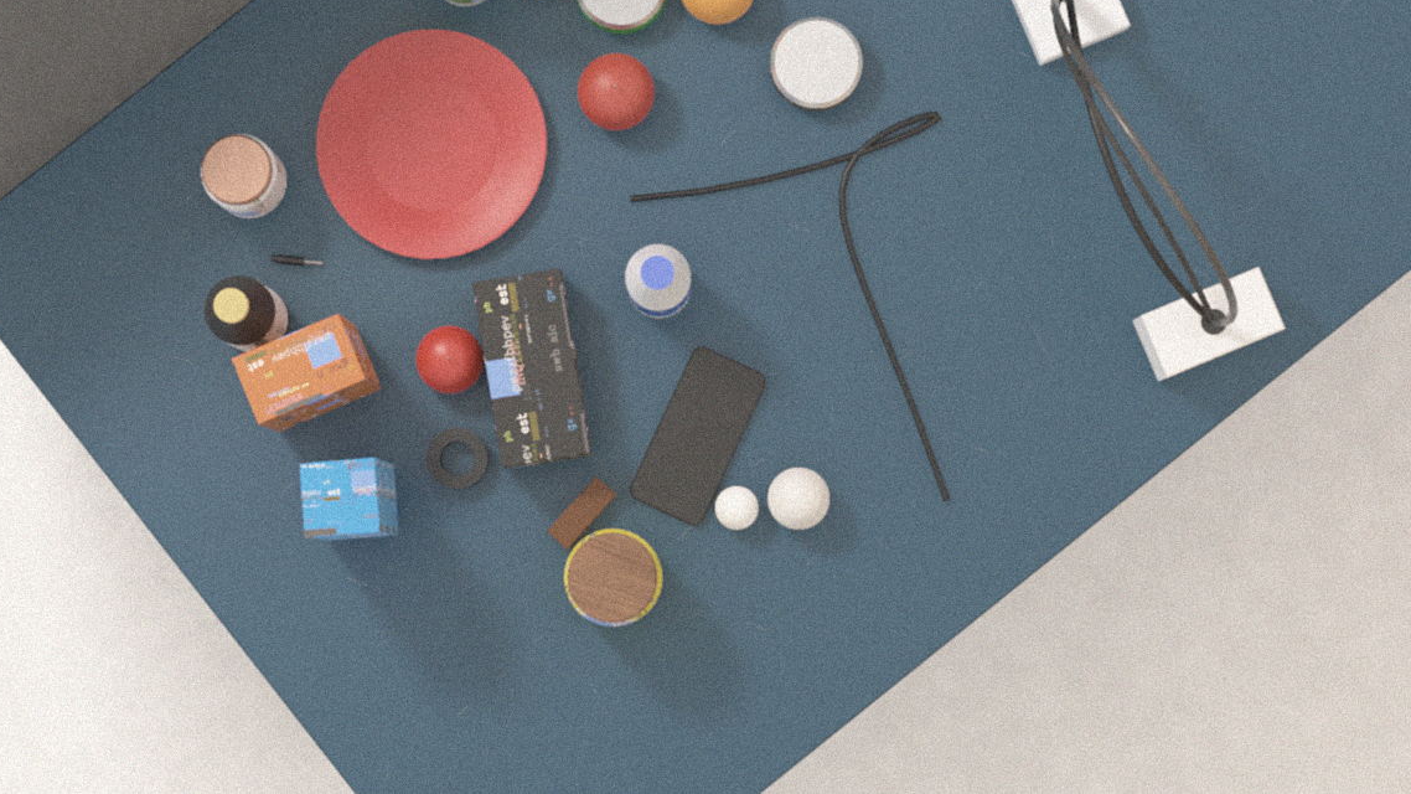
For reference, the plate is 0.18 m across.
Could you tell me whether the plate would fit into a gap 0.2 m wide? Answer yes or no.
yes

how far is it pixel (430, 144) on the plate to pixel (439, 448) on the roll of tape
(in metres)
I get 0.24 m.

